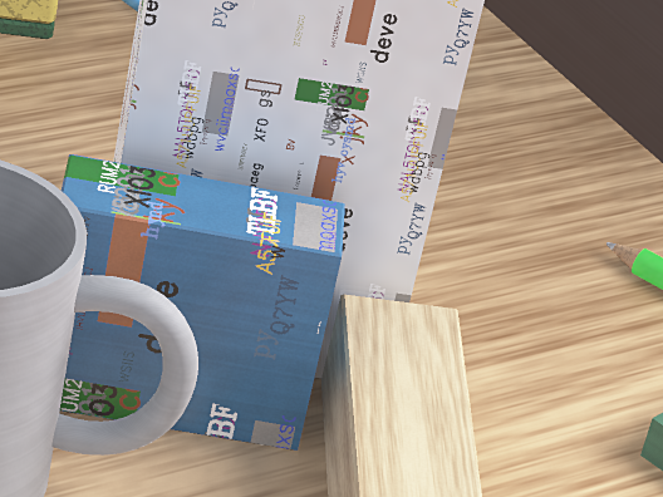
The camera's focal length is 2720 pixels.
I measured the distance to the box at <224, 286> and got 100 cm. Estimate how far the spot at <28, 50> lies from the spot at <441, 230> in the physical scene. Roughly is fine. approx. 21 cm
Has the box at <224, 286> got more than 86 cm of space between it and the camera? yes
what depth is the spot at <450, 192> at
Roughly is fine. approx. 122 cm
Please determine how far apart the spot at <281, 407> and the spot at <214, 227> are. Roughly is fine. approx. 8 cm
